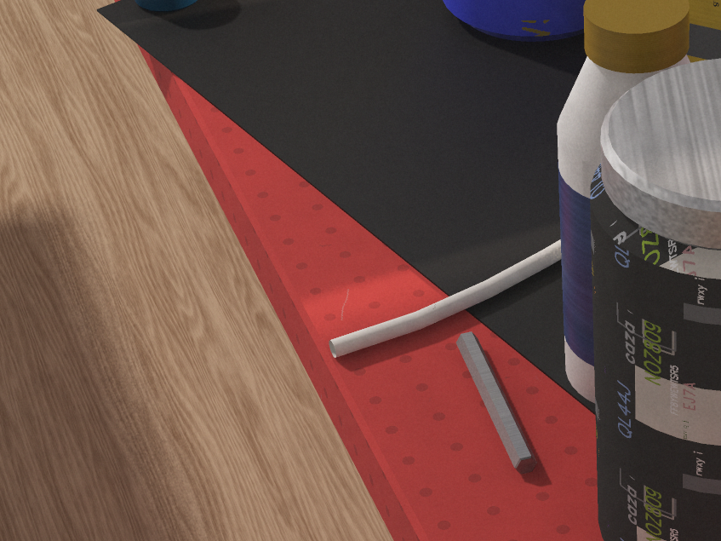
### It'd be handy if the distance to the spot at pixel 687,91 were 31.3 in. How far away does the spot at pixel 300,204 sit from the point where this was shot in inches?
32.3 in

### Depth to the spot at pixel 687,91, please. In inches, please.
23.6 in

